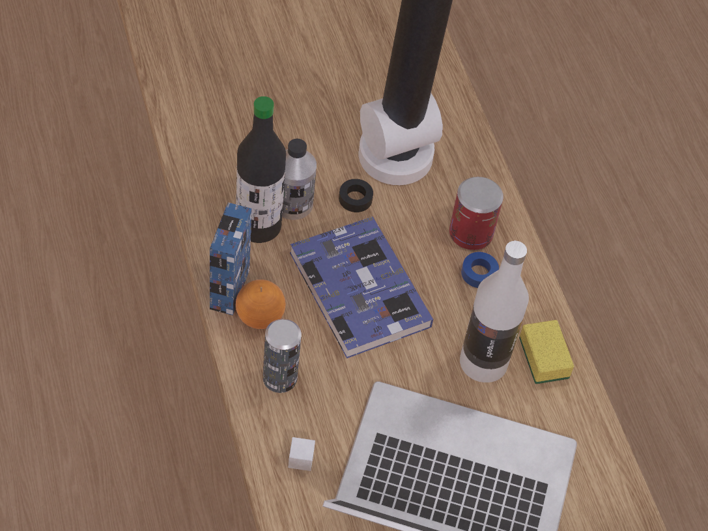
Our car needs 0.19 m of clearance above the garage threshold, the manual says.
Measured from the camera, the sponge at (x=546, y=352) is 2.25 m away.
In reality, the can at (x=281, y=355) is 0.05 m wide.
